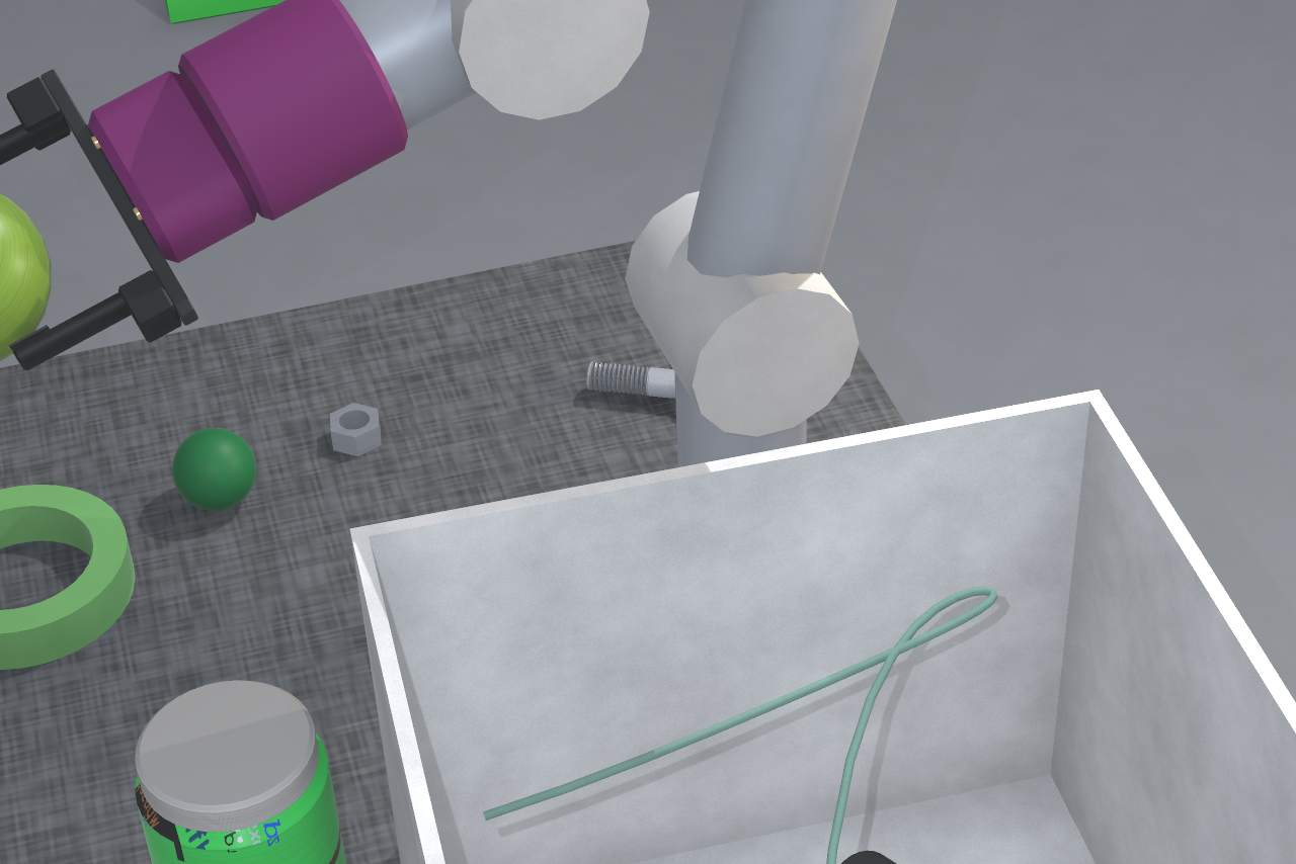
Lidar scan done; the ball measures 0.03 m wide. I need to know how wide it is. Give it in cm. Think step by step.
Real size ≈ 3.0 cm (from the question)
So the width is 3.0 cm.
